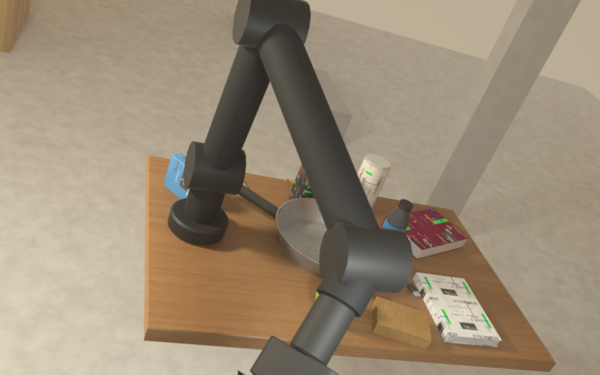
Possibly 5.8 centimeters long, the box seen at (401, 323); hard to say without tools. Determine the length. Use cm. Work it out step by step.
Depth: about 111.9 cm
Opposite edges: (372, 313), (430, 332)
Span in pixels = sqrt((430 - 372)^2 + (332 - 313)^2) = 61 px
Focal length: about 610 px
Real span = depth * span in pixels / focal length = 111.9 * 61 / 610 = 11.2 cm
